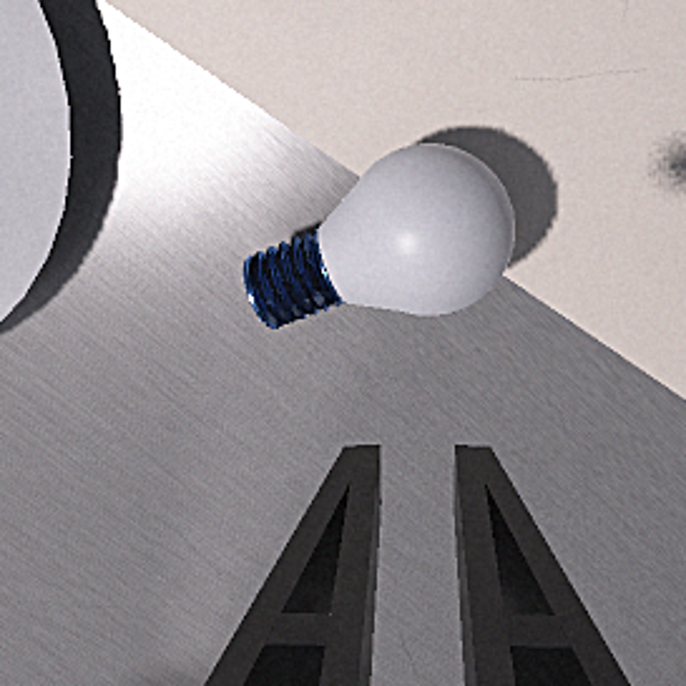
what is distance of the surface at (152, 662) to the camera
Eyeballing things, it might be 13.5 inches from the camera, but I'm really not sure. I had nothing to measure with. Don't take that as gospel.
13.7 inches
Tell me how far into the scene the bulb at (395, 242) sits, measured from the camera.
7.5 inches
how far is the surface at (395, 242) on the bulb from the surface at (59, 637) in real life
10 inches
